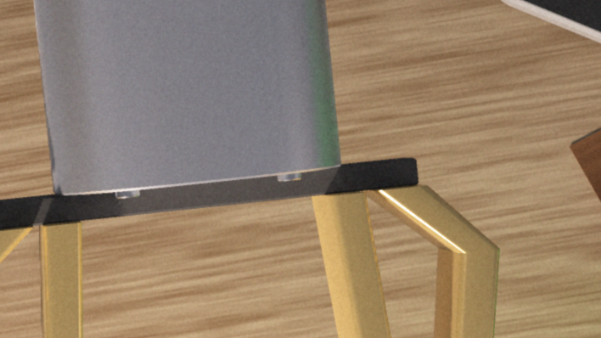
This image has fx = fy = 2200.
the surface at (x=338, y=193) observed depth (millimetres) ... 476
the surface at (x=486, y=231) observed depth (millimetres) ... 839
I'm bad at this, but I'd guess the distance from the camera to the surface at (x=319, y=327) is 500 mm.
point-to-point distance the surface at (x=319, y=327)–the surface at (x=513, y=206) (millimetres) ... 87
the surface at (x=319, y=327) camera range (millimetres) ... 833
